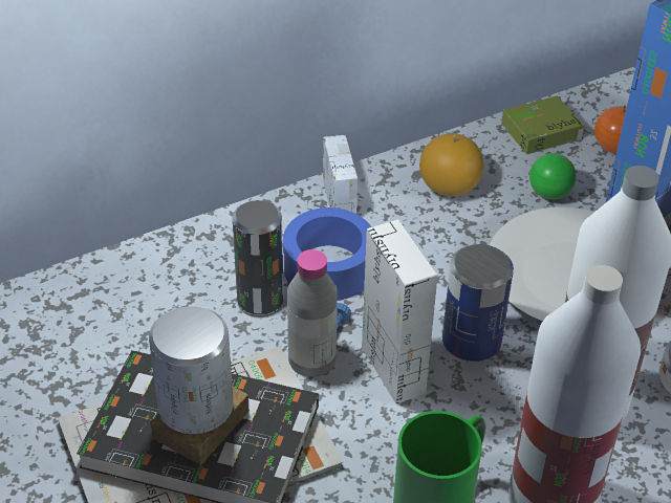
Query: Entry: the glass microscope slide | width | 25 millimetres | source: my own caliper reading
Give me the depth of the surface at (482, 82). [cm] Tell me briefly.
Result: Estimated at 204.1 cm.
